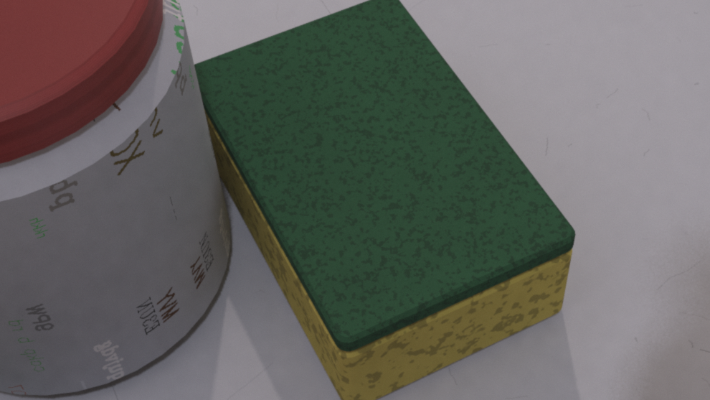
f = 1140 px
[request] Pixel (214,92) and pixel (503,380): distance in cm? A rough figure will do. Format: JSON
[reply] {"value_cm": 11}
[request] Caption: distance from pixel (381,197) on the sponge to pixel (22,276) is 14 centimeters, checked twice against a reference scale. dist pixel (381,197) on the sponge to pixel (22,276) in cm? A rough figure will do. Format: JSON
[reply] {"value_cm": 14}
